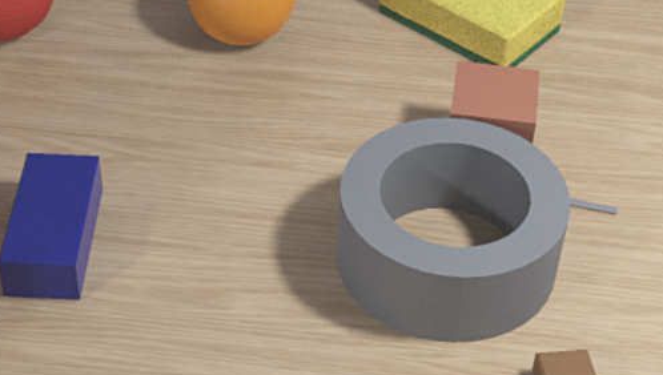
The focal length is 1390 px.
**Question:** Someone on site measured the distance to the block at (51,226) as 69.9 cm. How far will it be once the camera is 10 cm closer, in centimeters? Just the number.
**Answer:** 59.9

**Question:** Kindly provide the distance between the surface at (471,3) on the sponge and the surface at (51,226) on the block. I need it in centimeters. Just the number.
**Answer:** 30.1

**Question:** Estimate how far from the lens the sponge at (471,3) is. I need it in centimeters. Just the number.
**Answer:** 84.7

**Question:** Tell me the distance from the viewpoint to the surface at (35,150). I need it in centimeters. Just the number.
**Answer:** 78.1

